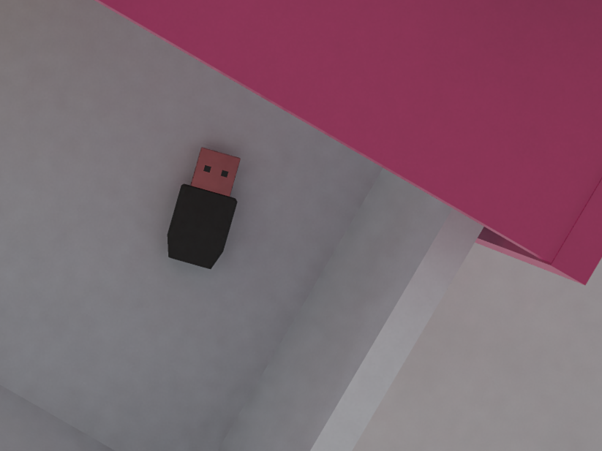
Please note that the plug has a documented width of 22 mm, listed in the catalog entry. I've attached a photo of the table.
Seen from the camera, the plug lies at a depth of 492 mm.
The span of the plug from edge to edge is 22 mm.
